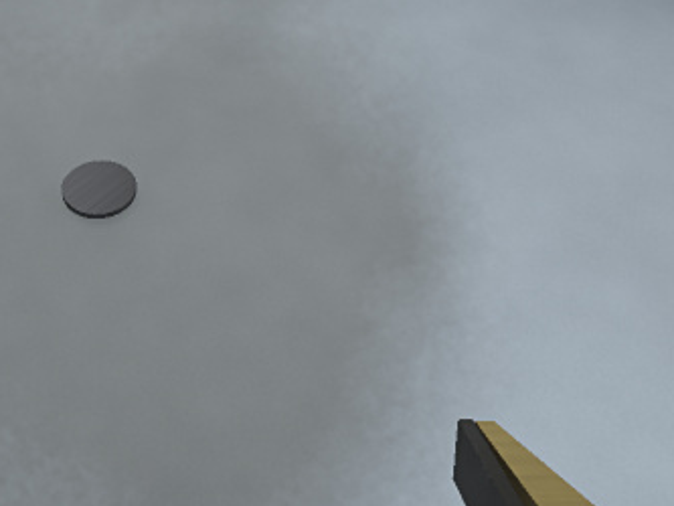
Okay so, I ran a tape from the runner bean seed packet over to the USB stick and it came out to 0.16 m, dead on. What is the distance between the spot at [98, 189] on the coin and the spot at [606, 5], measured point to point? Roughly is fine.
Roughly 0.21 m in a straight line.

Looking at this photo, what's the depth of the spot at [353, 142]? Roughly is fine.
0.24 m, roughly.

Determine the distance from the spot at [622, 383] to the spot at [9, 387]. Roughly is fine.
Around 0.14 m.

